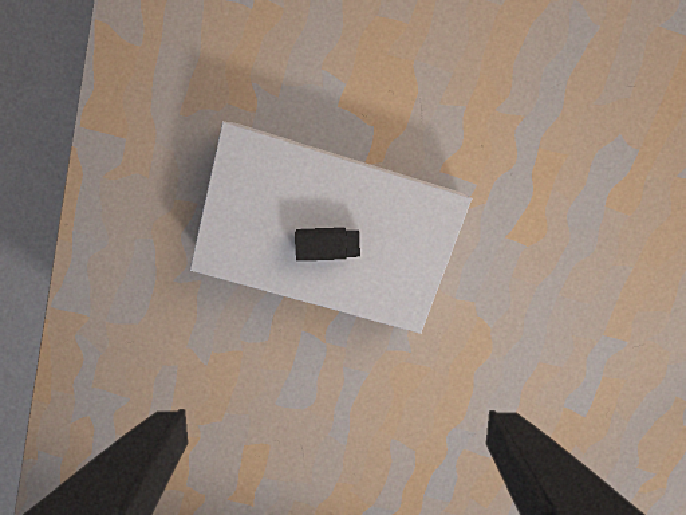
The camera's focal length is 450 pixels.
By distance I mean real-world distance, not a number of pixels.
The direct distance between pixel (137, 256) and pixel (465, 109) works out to 0.32 m.
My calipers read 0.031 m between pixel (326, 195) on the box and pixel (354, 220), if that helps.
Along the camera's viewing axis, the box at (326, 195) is 0.362 m out.
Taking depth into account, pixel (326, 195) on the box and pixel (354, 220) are 0.031 m apart.
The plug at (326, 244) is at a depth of 0.353 m.
